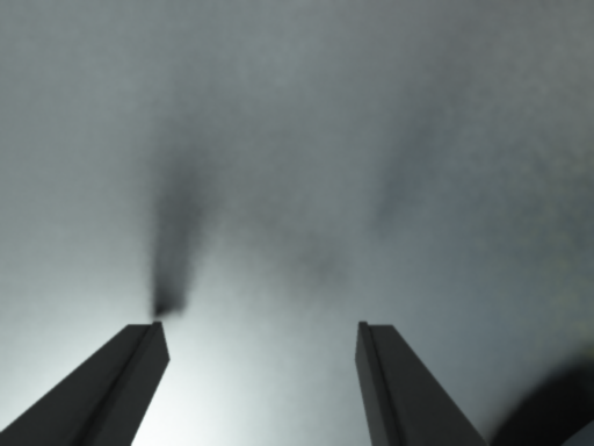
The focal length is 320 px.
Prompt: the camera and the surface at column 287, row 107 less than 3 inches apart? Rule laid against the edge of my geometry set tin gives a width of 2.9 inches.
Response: no

